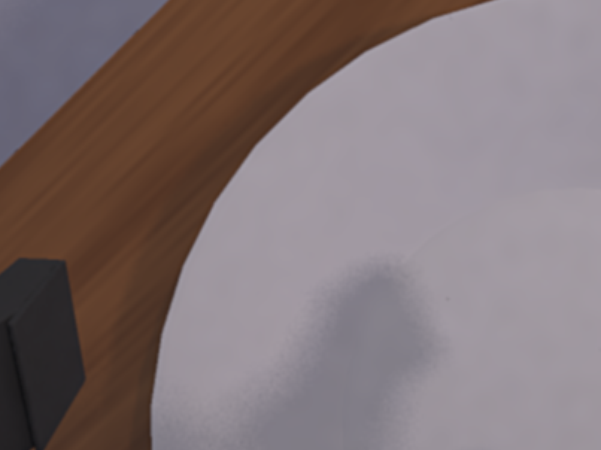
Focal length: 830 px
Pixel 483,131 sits 0.213 m from the camera.
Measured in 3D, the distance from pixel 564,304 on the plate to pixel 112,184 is 0.142 m.
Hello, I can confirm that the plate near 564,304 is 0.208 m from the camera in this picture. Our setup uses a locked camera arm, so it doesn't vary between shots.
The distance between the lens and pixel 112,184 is 0.265 m.
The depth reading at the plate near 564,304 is 0.208 m.
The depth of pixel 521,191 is 0.215 m.
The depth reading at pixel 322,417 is 0.227 m.
